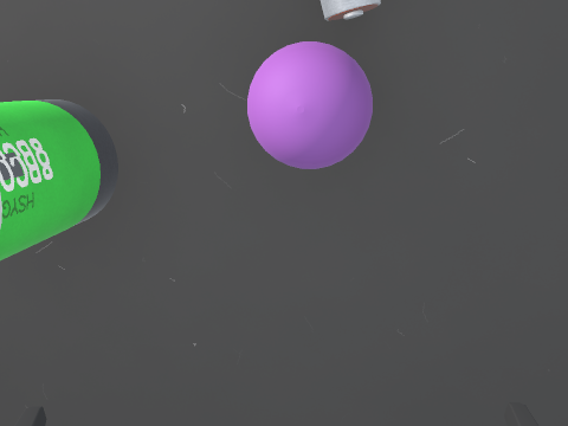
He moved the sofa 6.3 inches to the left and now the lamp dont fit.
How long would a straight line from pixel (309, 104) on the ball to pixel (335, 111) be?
0.3 inches
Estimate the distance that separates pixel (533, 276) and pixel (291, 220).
3.4 inches
